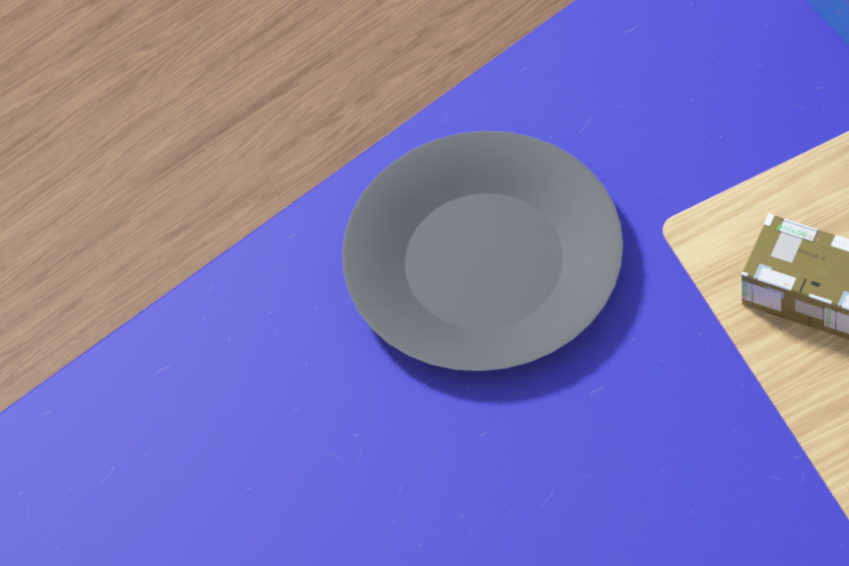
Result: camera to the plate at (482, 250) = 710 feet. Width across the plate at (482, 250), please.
0.6 feet
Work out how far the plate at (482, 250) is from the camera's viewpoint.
710 feet can't be right. It looks like about 7.7 feet.
